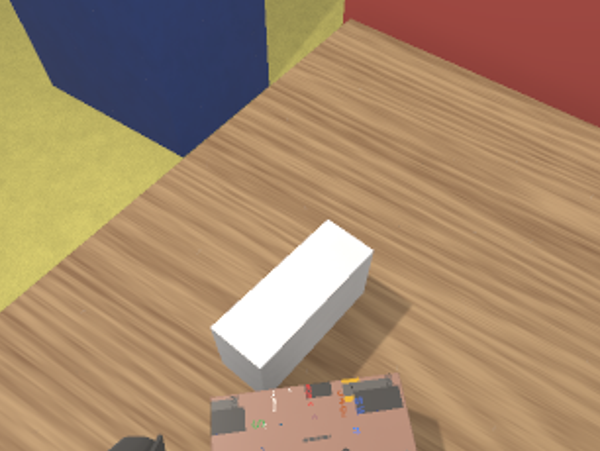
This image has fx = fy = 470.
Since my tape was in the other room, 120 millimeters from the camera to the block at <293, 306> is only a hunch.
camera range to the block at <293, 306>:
333 millimeters
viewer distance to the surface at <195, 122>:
1568 millimeters
